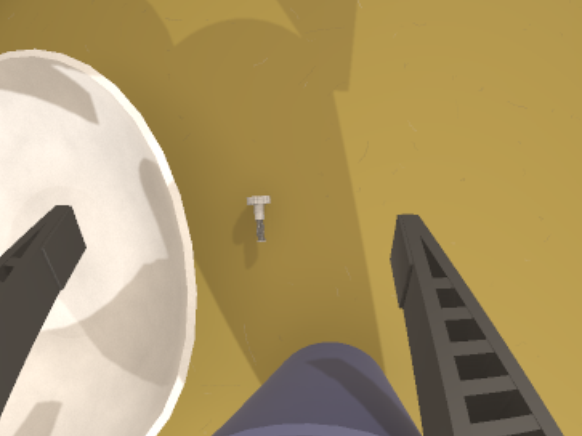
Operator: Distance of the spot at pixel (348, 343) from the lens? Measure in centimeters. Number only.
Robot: 17.7
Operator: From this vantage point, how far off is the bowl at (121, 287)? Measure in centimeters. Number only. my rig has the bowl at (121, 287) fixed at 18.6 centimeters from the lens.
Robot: 18.6
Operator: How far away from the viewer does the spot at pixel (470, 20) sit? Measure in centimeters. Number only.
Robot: 17
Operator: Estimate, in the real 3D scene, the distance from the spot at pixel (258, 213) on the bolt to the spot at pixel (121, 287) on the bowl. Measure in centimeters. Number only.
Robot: 7.3
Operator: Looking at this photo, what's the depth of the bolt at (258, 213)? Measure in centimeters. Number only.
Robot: 17.5
